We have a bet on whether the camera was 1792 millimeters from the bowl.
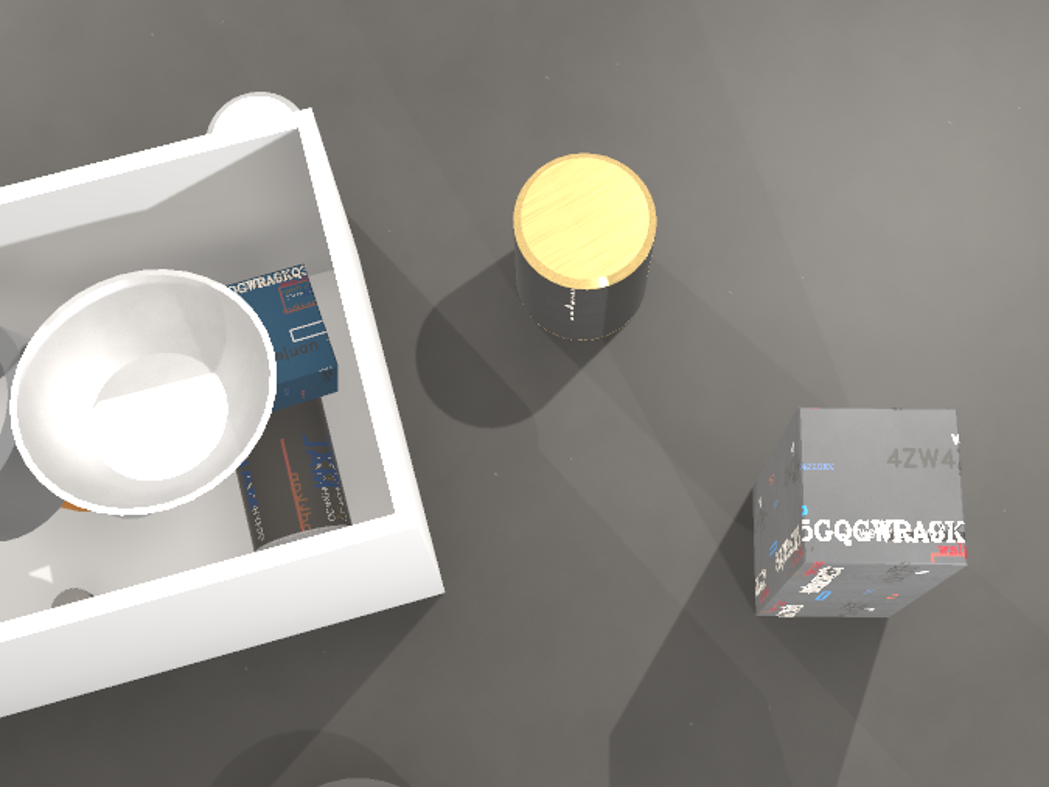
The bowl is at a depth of 878 millimeters.
